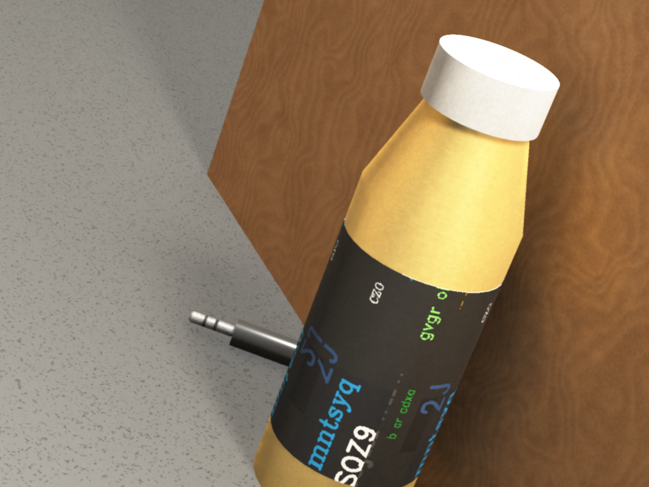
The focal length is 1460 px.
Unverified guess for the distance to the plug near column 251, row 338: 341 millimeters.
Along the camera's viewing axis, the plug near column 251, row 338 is 437 millimeters out.
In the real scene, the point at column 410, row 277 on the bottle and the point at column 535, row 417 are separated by 49 millimeters, point to point.
